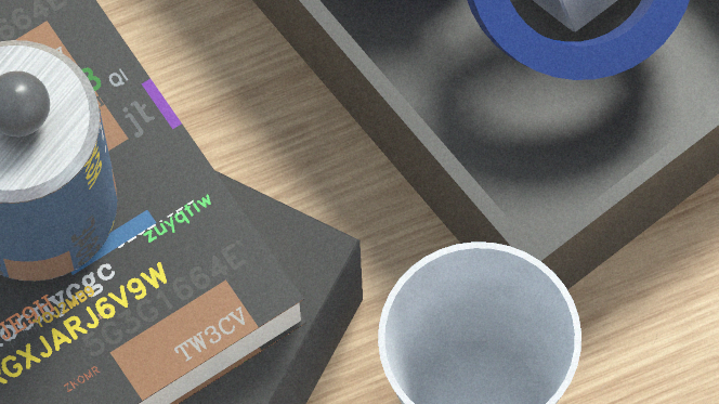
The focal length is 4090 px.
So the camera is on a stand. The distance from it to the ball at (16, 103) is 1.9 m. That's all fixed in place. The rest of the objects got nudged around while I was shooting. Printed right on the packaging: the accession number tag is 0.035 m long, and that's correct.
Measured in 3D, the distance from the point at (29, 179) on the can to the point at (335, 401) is 0.3 m.
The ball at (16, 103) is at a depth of 1.9 m.
